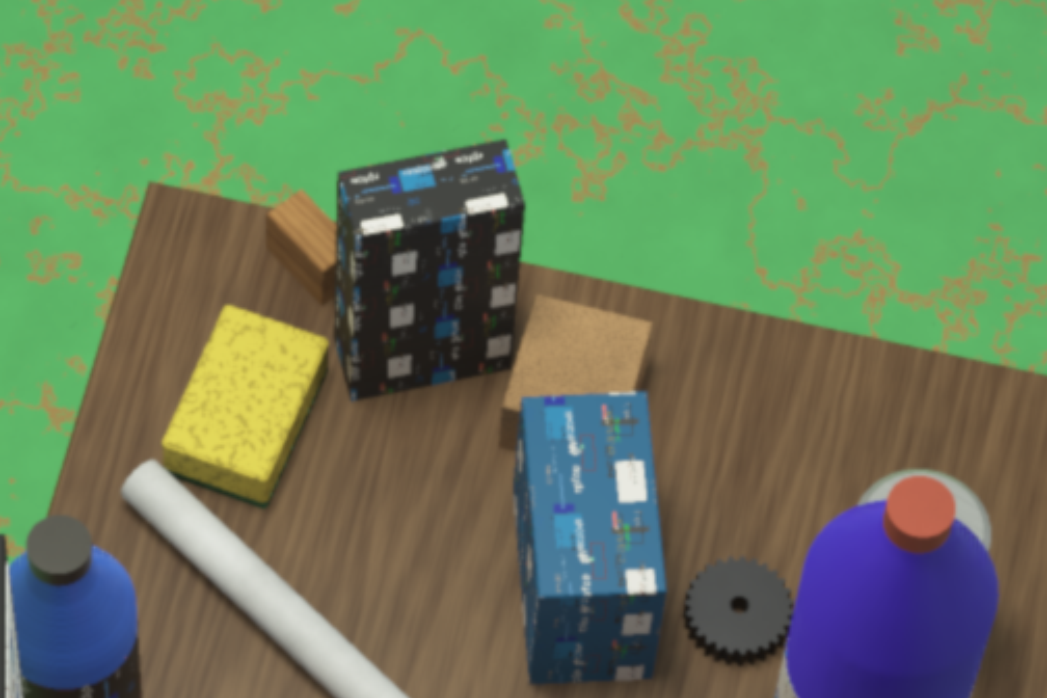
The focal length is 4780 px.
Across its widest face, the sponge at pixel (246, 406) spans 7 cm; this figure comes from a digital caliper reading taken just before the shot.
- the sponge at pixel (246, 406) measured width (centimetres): 7
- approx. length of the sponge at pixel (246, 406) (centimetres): 11
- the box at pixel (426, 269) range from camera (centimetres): 267
